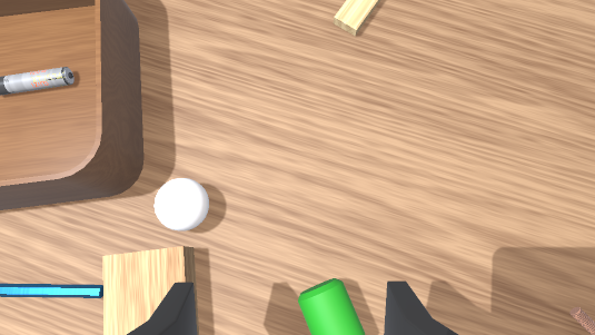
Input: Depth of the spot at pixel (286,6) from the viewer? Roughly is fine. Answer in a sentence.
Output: Measured from the camera, the spot at pixel (286,6) is 0.25 meters away.
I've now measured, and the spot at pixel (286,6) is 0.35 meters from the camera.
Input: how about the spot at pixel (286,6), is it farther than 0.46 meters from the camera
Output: no
